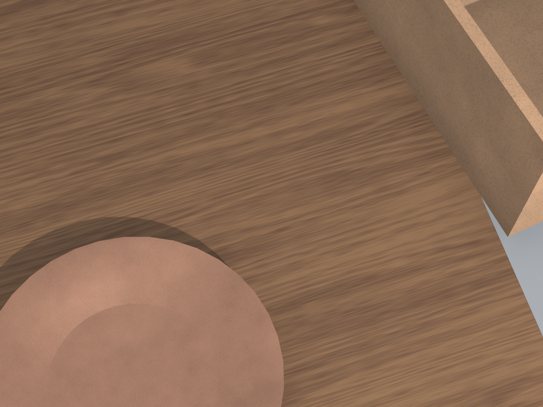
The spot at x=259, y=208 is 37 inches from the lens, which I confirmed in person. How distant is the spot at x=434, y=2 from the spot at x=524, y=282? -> 10.2 inches
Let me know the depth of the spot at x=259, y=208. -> 37 inches
